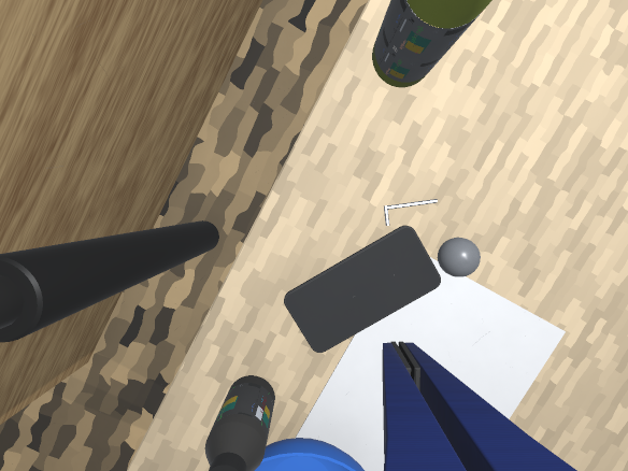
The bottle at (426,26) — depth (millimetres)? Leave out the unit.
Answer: 224
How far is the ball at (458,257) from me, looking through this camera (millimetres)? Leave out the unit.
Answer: 312
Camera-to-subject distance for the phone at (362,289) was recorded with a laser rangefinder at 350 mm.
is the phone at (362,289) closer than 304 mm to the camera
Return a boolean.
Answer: false
